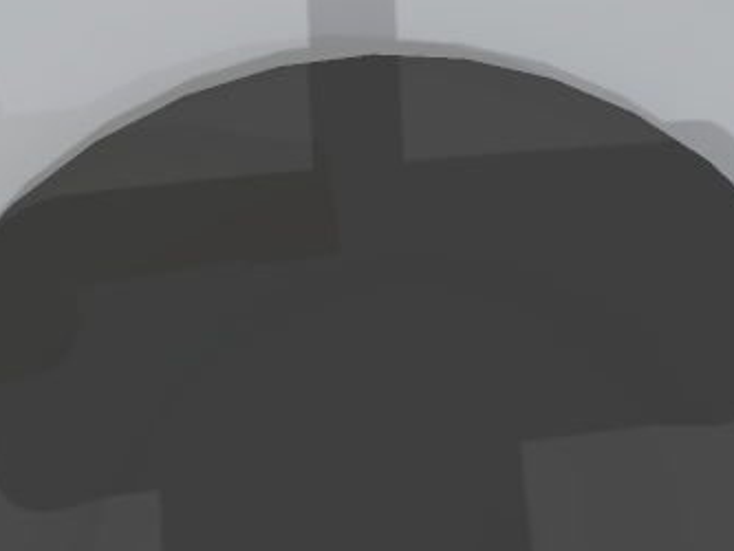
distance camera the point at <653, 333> I'd estimate 27 cm.
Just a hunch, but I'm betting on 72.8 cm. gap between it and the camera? That's 27 cm.
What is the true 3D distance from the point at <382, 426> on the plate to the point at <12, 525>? Straight line: 7.2 cm.
